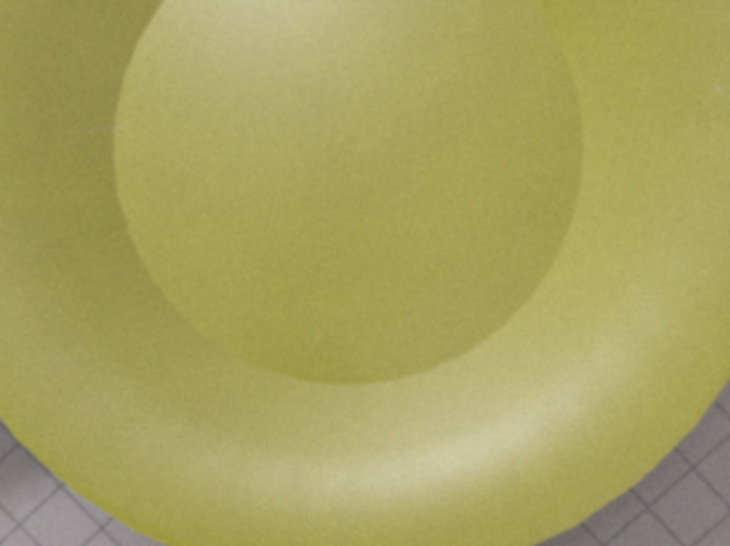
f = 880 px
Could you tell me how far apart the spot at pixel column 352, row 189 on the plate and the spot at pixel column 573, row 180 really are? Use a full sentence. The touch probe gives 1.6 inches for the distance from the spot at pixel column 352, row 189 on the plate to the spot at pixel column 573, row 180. A straight line from the spot at pixel column 352, row 189 on the plate to the spot at pixel column 573, row 180 would be 1.6 inches long.
